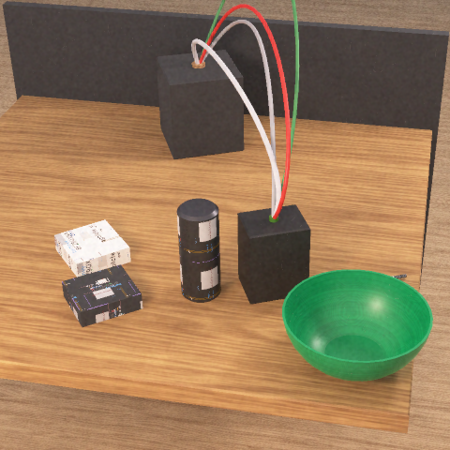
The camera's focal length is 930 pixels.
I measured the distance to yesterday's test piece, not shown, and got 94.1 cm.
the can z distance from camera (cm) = 117.2
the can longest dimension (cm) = 13.9
